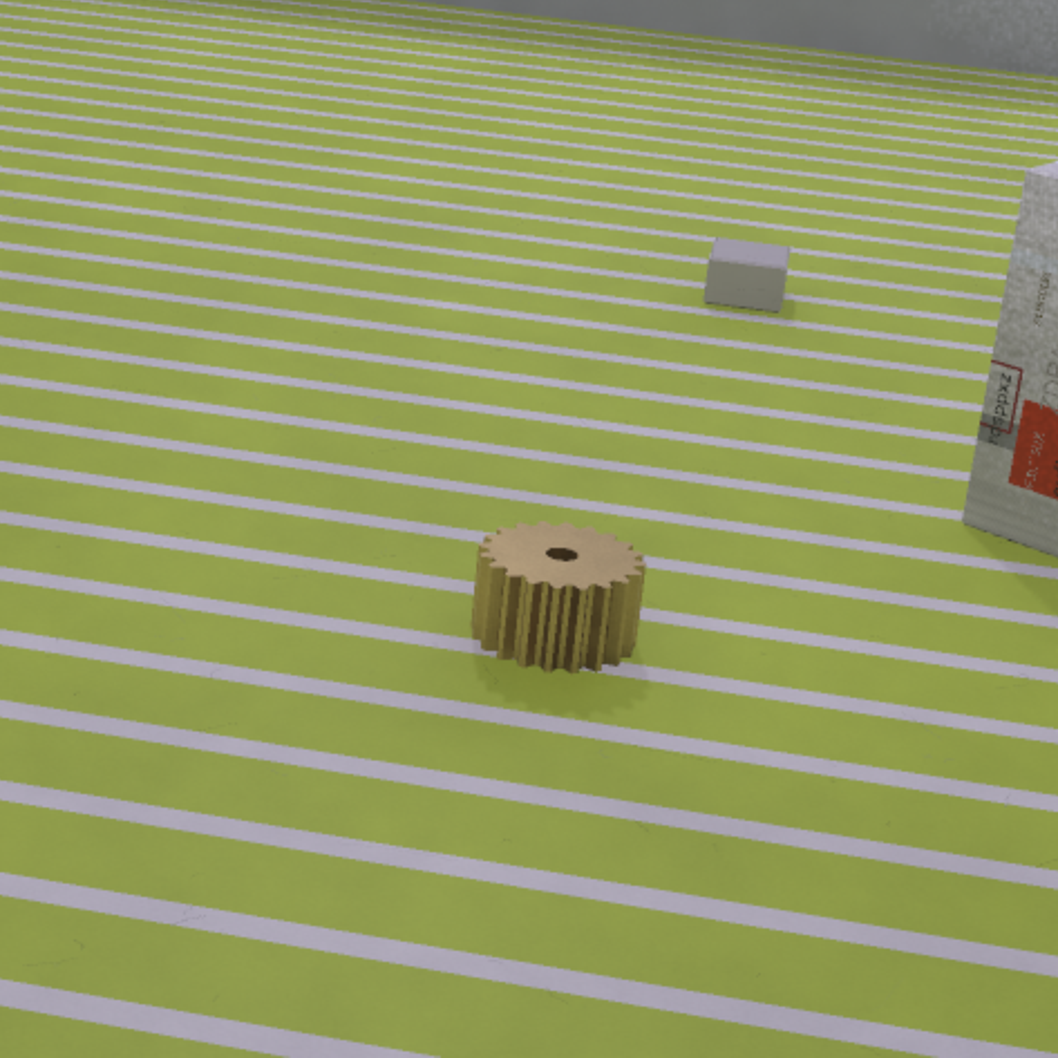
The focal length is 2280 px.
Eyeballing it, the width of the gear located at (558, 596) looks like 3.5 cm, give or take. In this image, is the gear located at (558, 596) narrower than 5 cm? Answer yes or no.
Yes.
